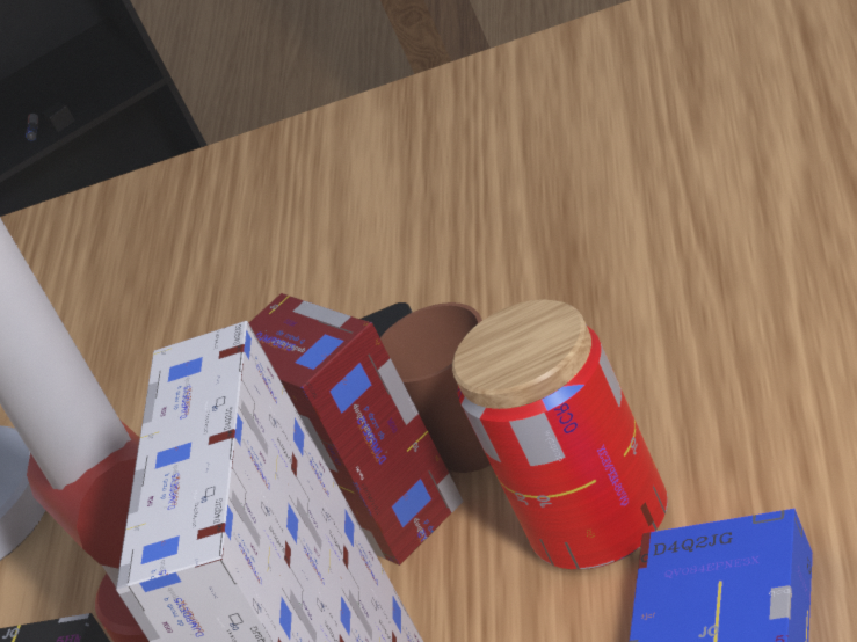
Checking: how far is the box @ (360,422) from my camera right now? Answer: 1.44 m
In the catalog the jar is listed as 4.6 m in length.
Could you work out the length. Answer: About 0.17 m, going by the photo. Is 4.6 m a typo?
